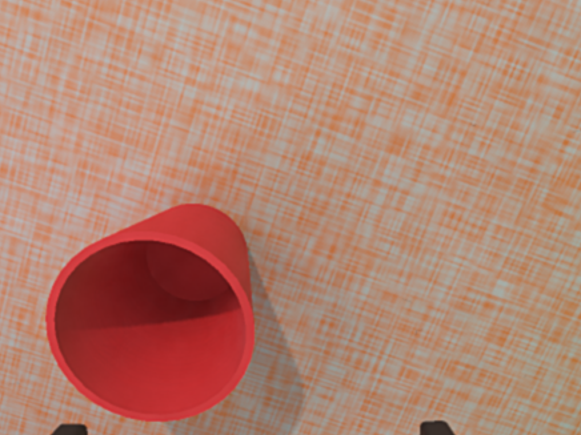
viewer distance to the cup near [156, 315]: 24.8cm.
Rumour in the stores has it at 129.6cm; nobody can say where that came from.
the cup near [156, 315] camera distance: 24.8cm.
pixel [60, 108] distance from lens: 24.6cm.
